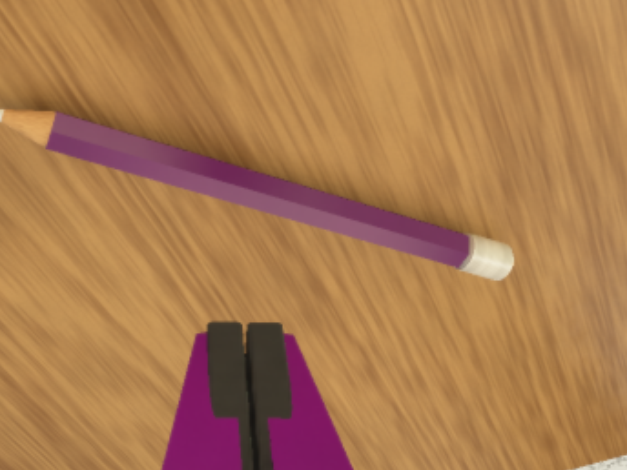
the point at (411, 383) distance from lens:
222 millimeters
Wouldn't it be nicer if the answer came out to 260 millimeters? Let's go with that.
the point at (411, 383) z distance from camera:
222 millimeters
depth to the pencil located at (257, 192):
159 millimeters
